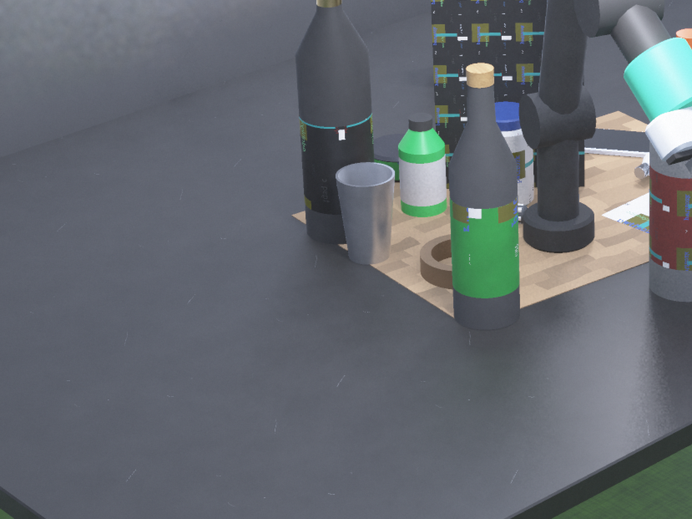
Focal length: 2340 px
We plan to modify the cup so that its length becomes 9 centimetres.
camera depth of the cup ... 276 centimetres
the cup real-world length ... 12 centimetres
